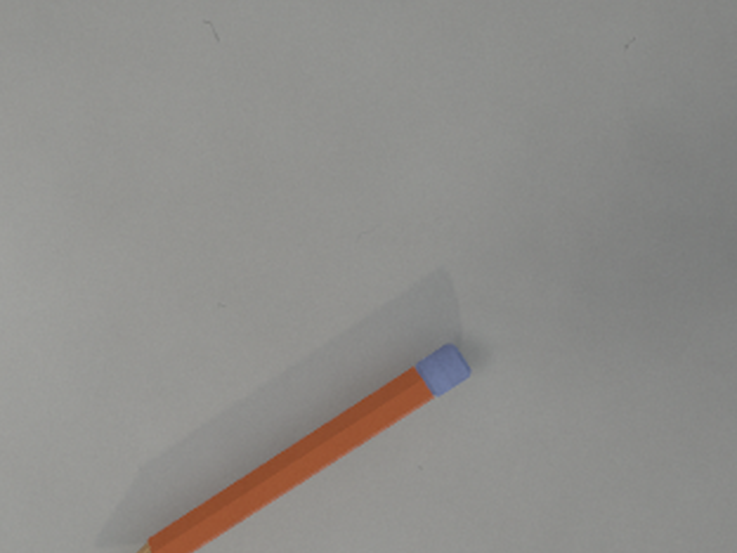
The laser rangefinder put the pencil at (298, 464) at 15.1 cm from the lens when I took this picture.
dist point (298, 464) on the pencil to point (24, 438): 5 cm.
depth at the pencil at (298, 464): 15.1 cm.
